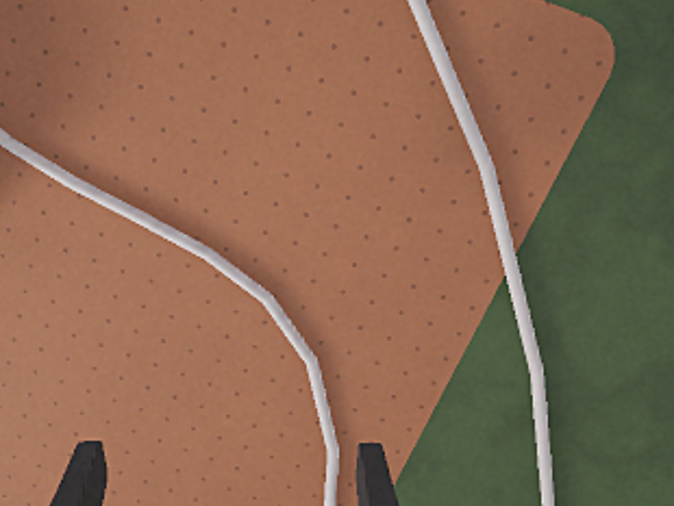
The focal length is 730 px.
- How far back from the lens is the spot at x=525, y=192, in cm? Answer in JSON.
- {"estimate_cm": 18}
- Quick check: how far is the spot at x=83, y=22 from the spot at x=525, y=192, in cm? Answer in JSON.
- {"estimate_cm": 11.2}
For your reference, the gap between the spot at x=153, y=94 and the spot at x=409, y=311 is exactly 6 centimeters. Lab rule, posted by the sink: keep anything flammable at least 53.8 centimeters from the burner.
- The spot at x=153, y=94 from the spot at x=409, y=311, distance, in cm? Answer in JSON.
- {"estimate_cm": 6}
